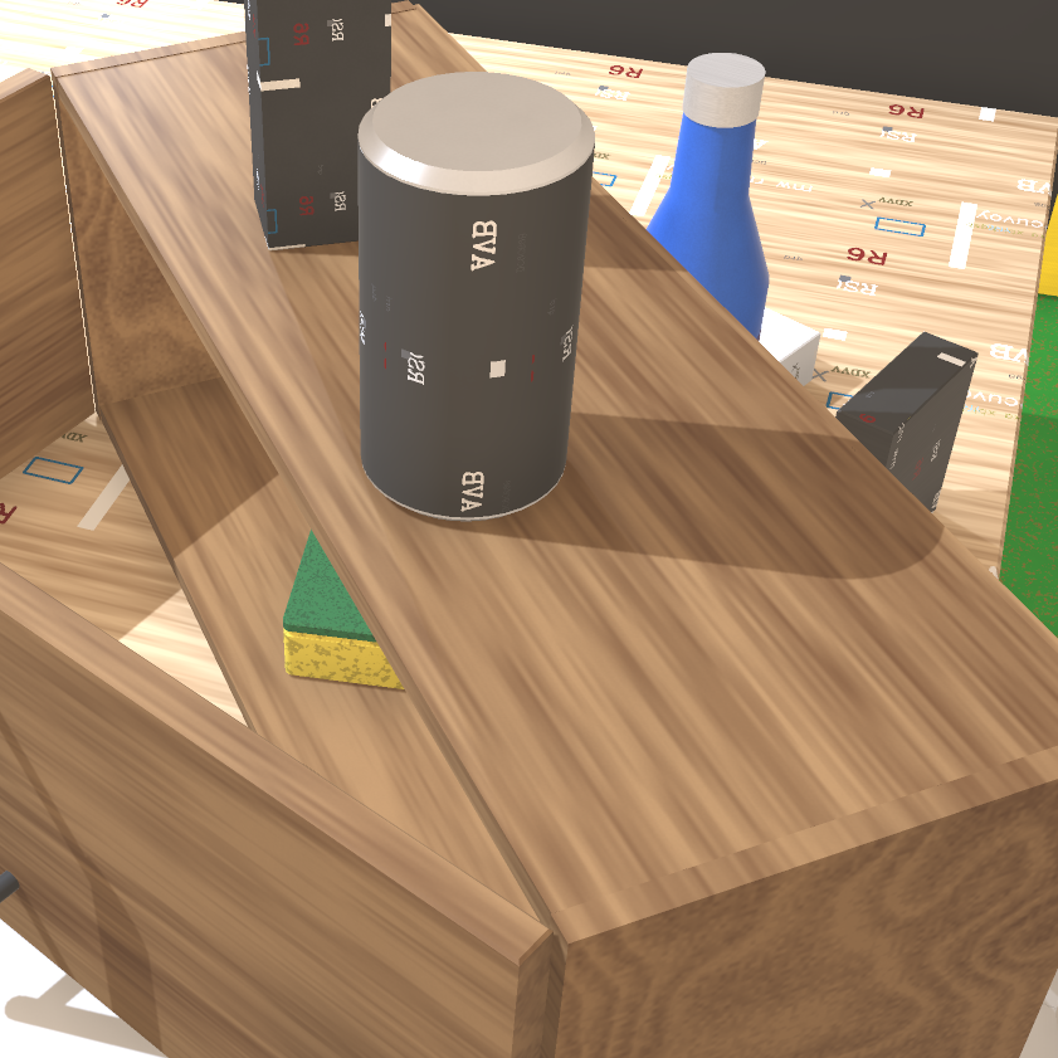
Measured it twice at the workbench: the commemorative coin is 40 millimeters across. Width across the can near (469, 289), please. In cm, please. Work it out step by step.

Distance ≈ 51.1 cm
Opposite edges: (359, 296), (580, 296)
Apparent size = 580 - 359 = 221 px
Focal length ≈ 1760 px
True size = distance * apparent size / focal length = 51.1 * 221 / 1760 = 6.4 cm
